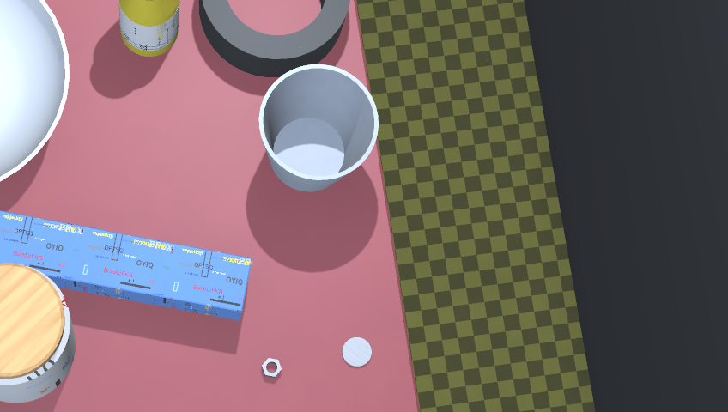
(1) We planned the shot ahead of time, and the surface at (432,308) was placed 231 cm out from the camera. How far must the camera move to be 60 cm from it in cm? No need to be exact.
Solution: 171
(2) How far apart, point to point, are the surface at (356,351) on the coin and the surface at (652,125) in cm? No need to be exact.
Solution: 55
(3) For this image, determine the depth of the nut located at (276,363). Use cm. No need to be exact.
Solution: 149
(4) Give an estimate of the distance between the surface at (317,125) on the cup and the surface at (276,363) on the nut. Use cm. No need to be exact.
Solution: 20
